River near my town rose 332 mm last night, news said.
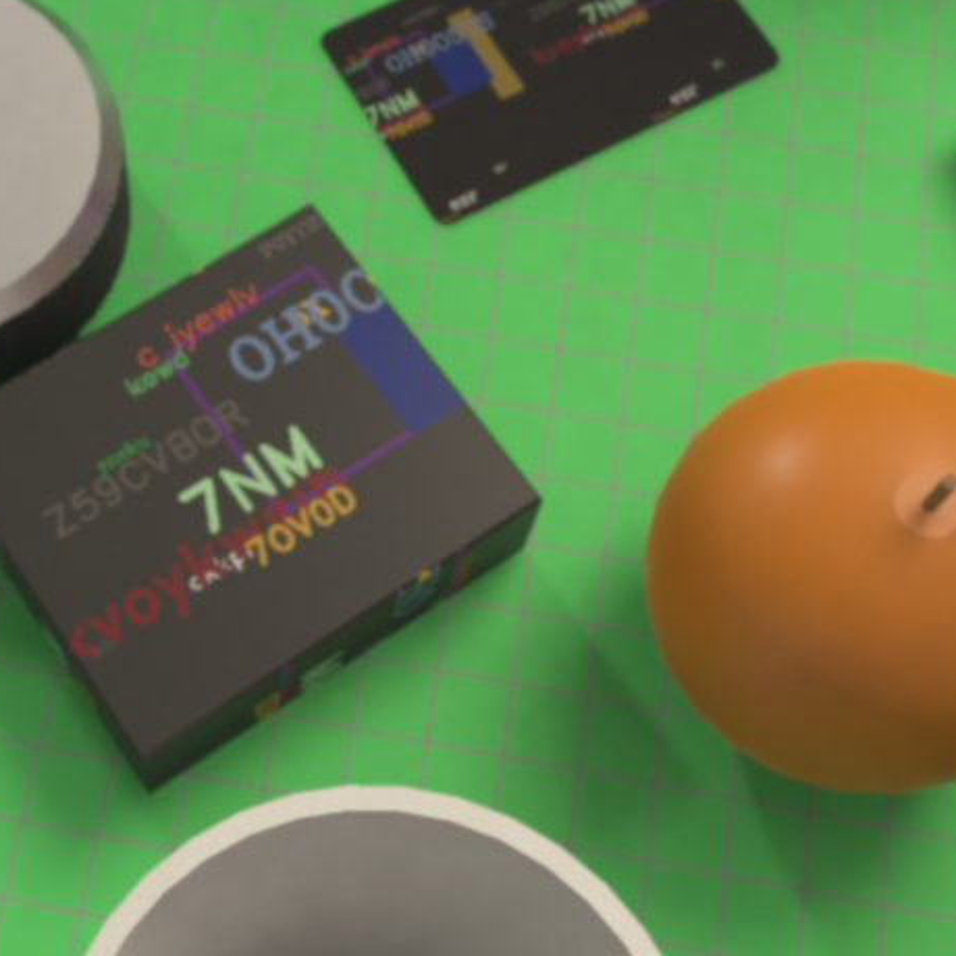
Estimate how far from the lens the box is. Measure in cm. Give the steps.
Physical size ≈ 8.7 cm
Opposite edges: (34, 615), (431, 357)
Size in pixels = √((431 - 34)² + (615 - 357)²) = 473 px
Focal length ≈ 1900 px
Distance from the camera = focal length × physical size / size in pixels = 1900 × 8.7 / 473 = 34.9 cm
